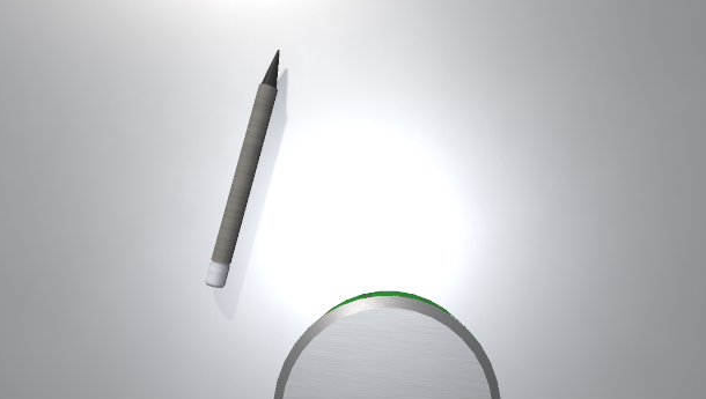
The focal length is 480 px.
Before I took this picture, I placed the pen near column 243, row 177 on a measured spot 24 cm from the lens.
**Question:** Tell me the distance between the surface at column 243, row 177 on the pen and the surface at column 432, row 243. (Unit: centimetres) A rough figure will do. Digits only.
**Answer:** 10

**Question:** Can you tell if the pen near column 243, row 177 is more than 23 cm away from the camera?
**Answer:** yes

